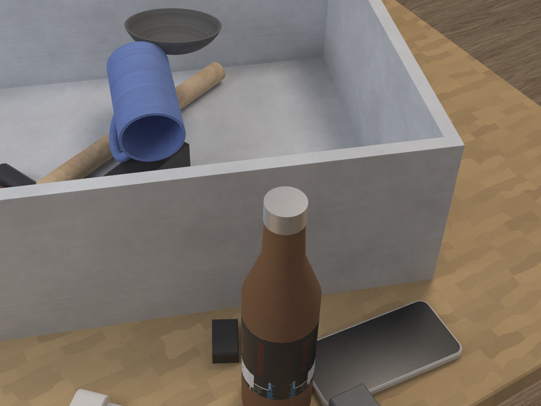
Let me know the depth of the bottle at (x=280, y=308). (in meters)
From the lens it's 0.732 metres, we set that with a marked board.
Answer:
0.732 metres, as you mentioned.
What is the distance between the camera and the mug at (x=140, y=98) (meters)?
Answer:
The depth is 0.981 metres.
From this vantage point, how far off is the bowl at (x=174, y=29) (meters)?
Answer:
That's 1.152 metres.
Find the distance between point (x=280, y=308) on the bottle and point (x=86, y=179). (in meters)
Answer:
It comes to 0.232 metres.
